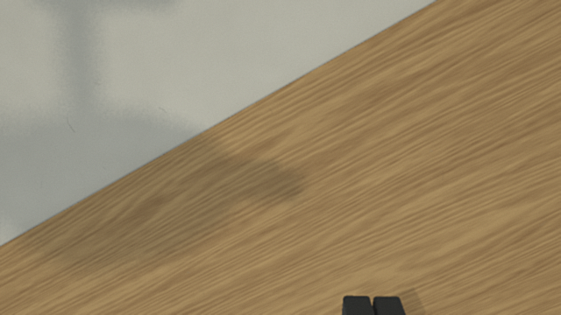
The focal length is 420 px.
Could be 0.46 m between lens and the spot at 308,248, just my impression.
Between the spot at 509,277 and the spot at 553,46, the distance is 0.15 m.
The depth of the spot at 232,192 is 0.26 m.
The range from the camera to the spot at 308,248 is 0.27 m.
